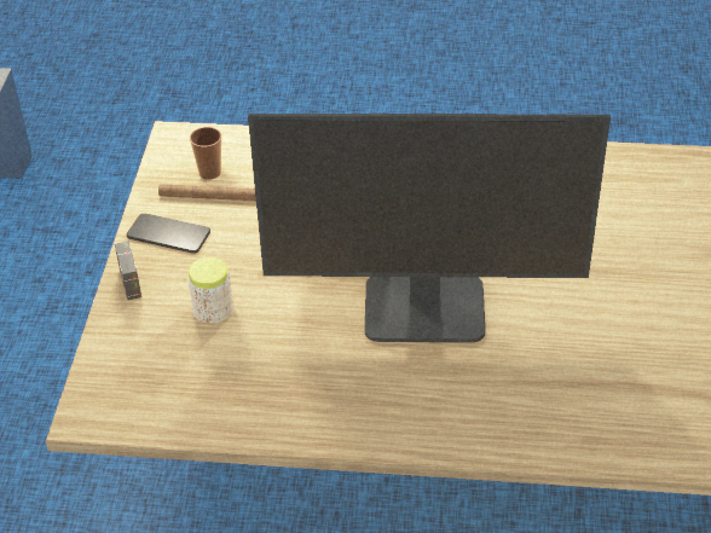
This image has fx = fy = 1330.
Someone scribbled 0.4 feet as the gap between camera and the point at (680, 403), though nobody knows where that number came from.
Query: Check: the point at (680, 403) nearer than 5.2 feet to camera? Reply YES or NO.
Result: NO
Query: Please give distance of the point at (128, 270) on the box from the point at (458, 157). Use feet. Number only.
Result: 2.2
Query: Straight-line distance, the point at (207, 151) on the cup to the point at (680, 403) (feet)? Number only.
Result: 3.5
